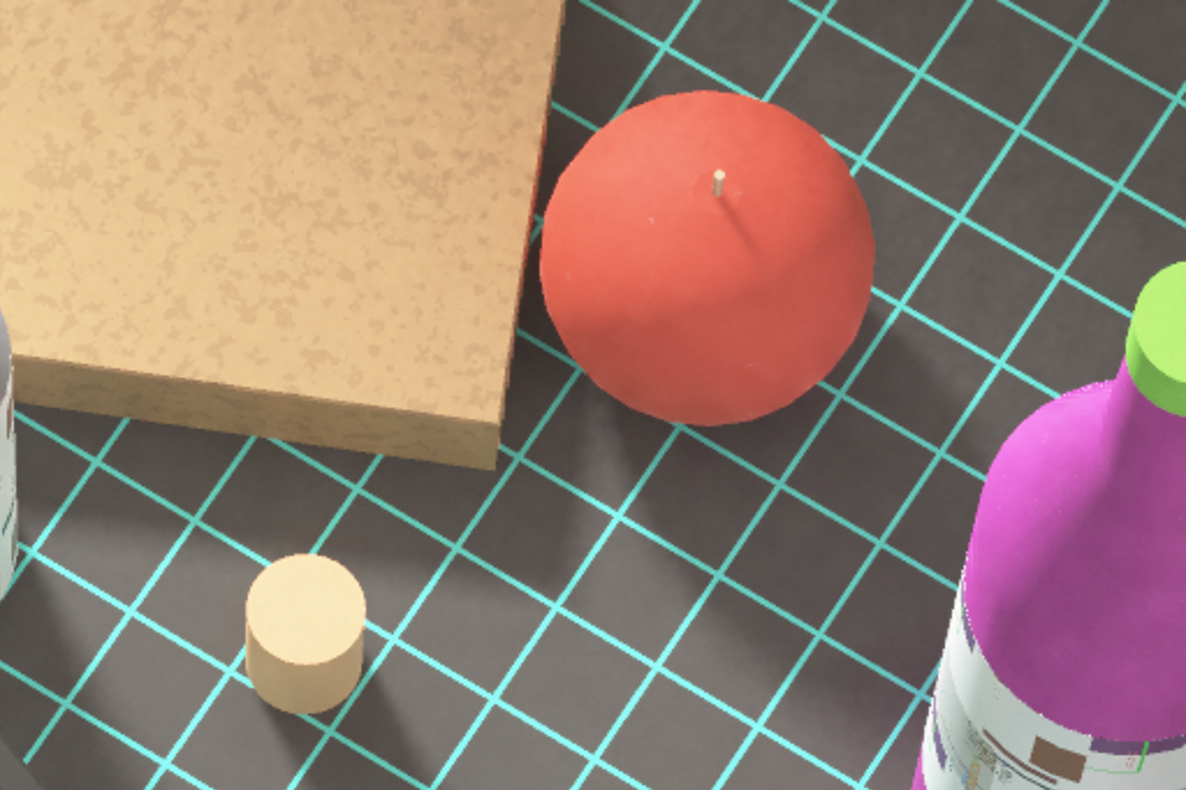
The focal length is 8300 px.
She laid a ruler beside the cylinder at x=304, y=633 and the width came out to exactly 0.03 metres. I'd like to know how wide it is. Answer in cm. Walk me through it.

True span = 3.0 cm (from the question)
So the width is 3.0 cm.
